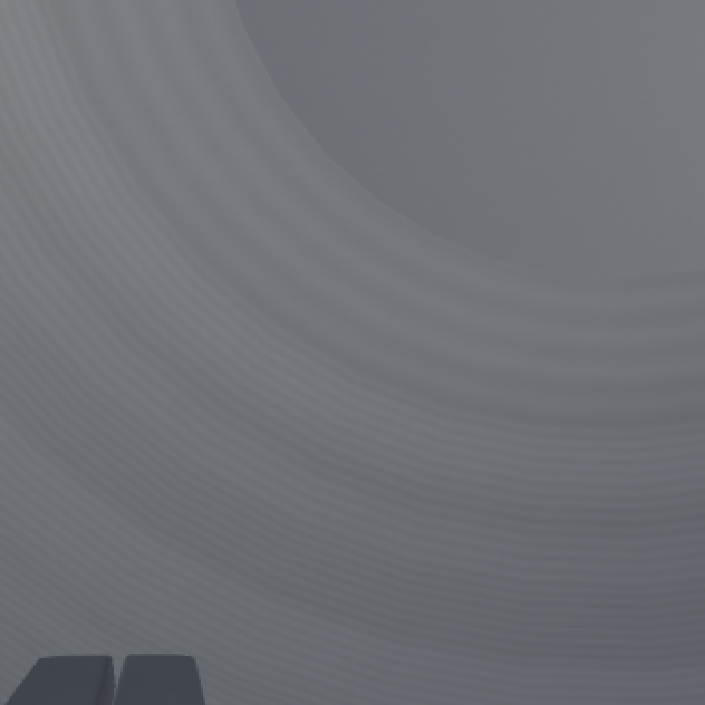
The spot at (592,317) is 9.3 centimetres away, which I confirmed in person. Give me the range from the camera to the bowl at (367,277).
9.1 centimetres
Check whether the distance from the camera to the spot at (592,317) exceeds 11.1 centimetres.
no
